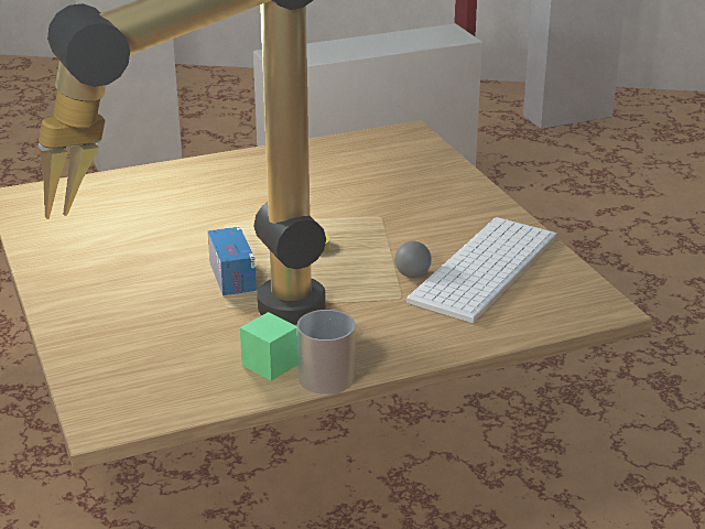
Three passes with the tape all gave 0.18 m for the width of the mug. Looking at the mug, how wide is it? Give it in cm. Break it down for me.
Actual size = 18.0 cm, as given
There's nothing to calculate: the width is 18.0 cm.
